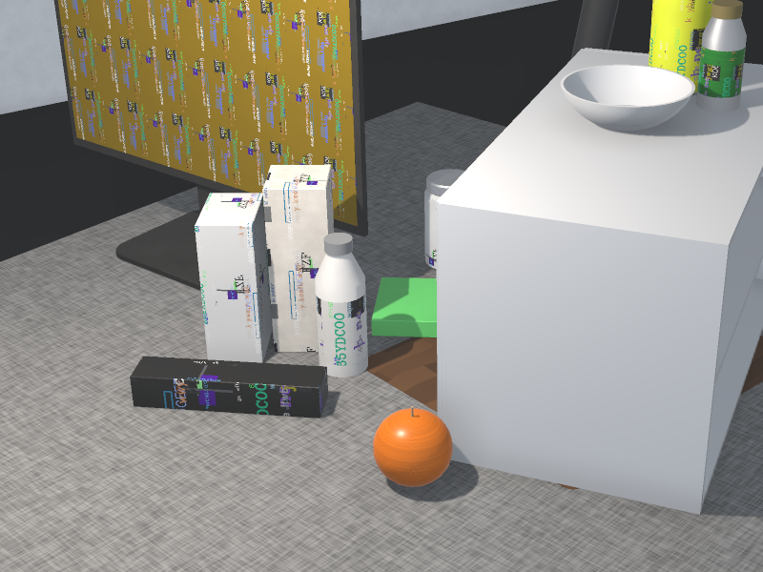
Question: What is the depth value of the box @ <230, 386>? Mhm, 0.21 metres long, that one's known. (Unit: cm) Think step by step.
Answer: True size ~ 21.0 cm (given)
Edge pixels: (129, 380), (327, 392)
Size in the image = sqrt((327 - 129)**2 + (392 - 380)**2) = 198 px
Focal length ~ 1320 px
Depth = focal length * true size / size in the image = 1320 * 21.0 / 198 = 140.0 cm
